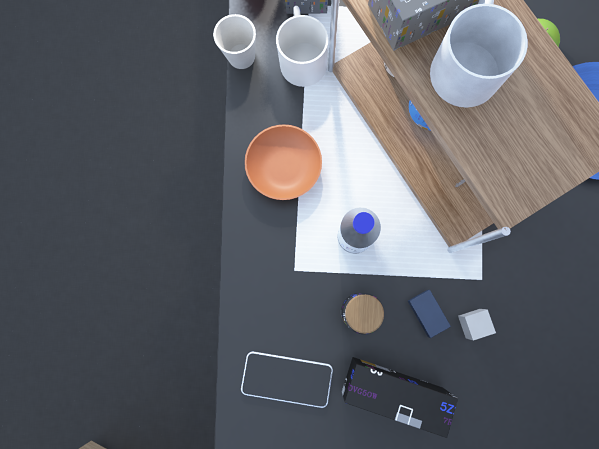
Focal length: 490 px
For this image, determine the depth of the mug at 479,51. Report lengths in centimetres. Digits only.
62.9
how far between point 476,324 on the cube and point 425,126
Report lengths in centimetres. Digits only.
34.6
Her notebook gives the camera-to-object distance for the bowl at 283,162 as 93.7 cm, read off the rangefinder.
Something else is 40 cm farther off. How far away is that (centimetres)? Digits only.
133.7
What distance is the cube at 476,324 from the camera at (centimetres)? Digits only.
84.5
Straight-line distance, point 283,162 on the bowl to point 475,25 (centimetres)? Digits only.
42.6
